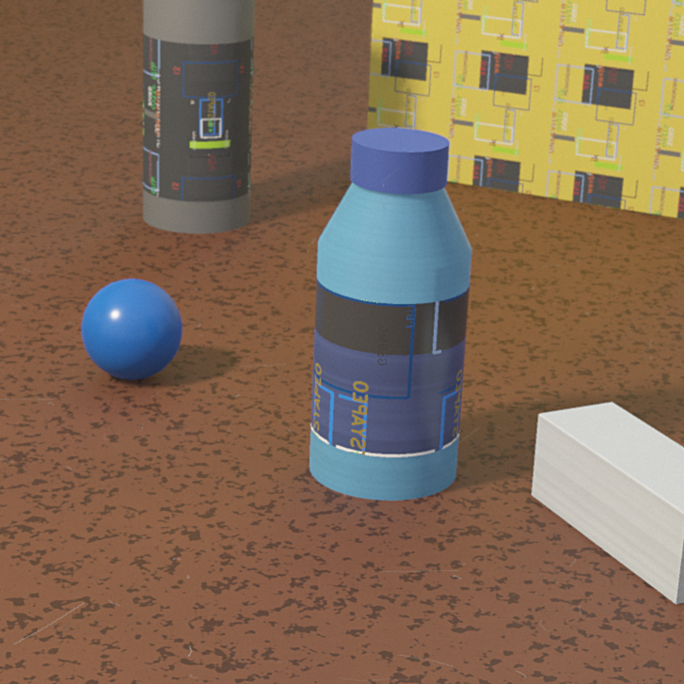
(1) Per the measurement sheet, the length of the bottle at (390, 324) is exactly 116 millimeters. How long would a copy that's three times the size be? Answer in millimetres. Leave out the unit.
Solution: 348
